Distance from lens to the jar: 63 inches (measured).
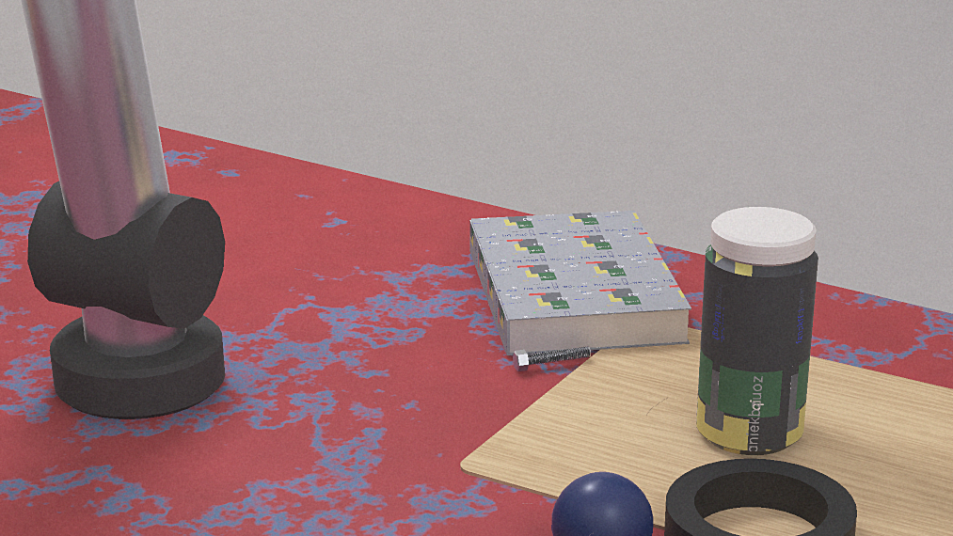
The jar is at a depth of 63 inches.
